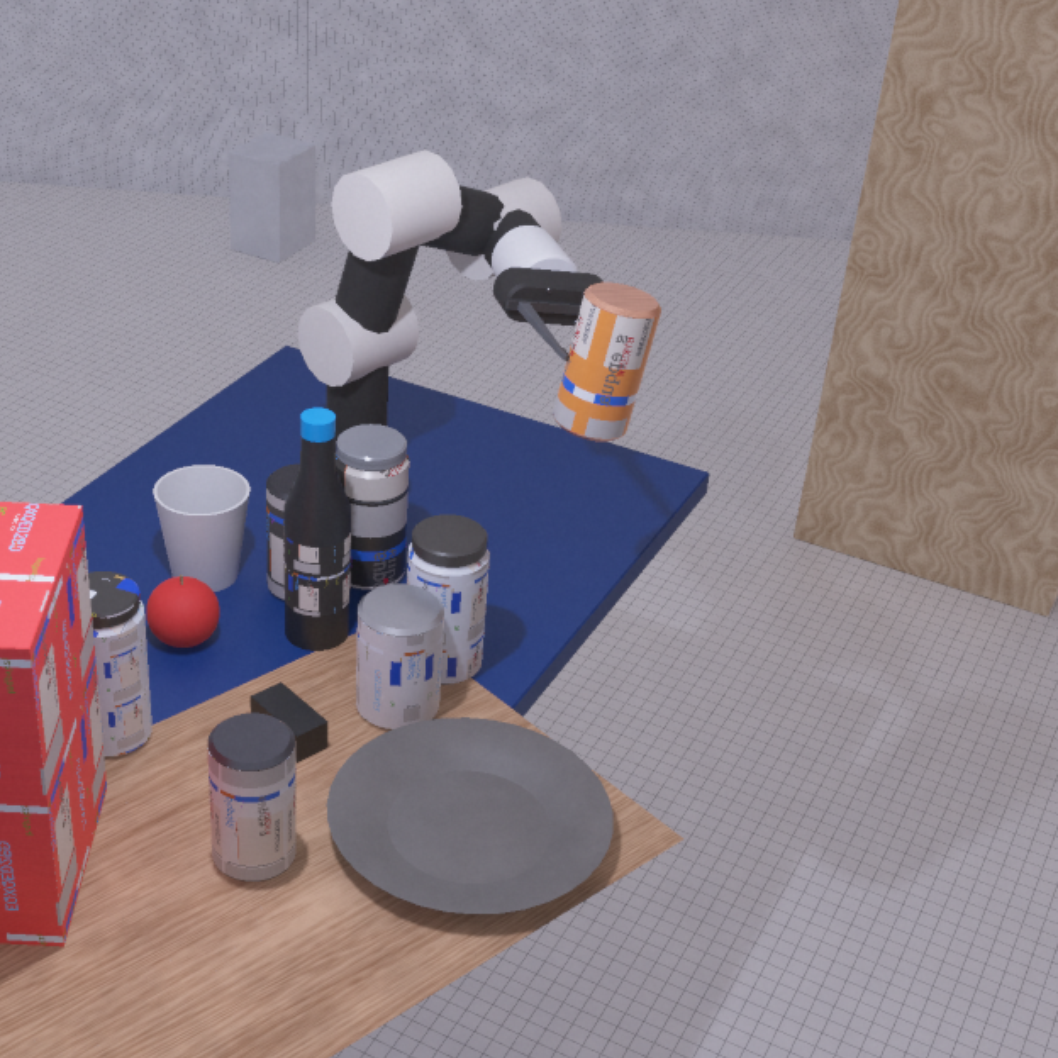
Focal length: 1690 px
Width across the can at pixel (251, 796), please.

approximately 6 cm

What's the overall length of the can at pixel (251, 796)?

approximately 13 cm

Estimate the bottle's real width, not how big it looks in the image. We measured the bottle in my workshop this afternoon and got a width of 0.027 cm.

It looks closer to 6 cm, so I'd double-check that 0.027 cm.

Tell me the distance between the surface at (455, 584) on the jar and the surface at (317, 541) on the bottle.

approximately 13 cm

